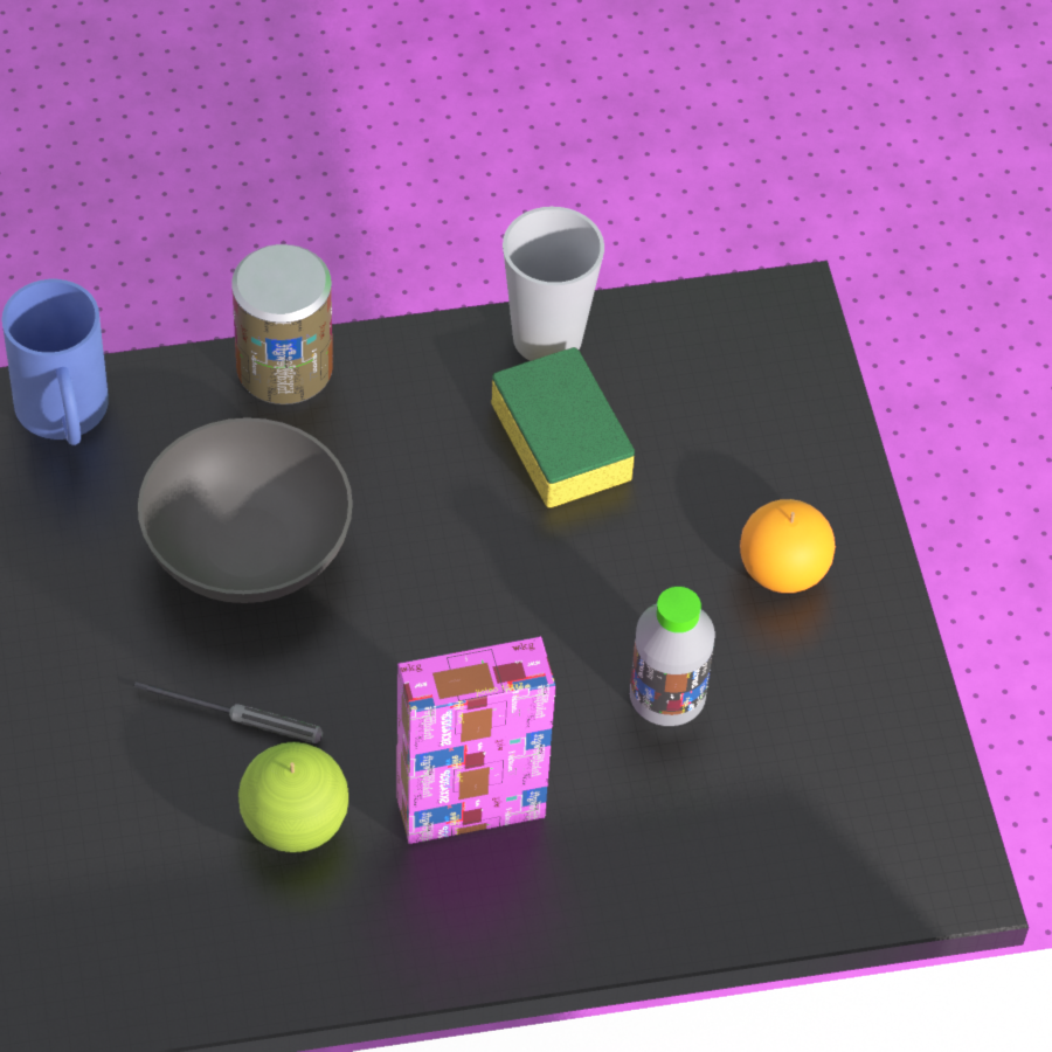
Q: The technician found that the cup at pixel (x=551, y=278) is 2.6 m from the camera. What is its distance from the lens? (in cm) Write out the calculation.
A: Depth ≈ 260.0 cm, as given
Answer: 260.0 cm
